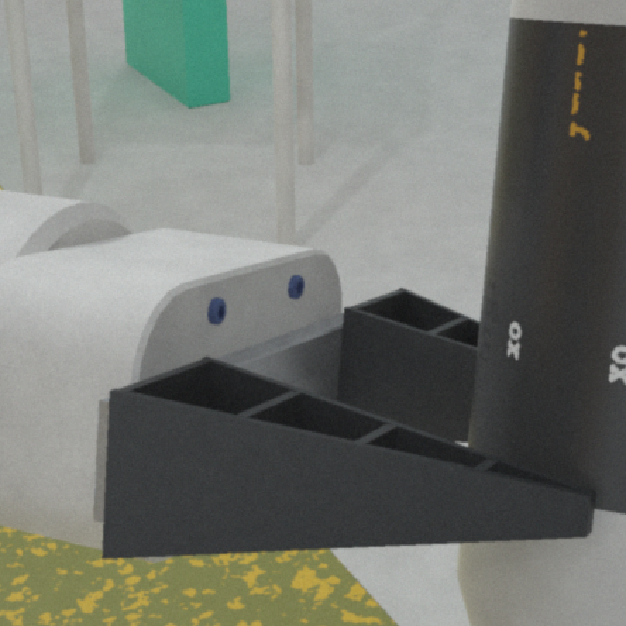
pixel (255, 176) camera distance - 270 cm
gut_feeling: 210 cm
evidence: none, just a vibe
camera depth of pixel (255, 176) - 270 cm
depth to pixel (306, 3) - 262 cm
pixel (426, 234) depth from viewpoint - 246 cm
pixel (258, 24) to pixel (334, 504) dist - 335 cm
